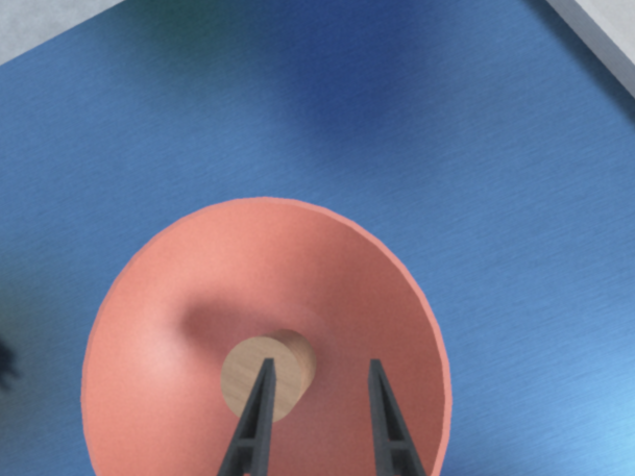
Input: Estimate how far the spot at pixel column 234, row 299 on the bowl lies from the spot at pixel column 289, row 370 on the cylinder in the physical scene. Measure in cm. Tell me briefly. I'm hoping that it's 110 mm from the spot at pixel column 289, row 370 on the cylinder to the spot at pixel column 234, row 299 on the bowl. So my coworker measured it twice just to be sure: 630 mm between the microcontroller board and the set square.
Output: Around 8 cm.
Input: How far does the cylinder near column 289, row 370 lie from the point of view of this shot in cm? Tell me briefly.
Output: It's about 19.8 cm away.
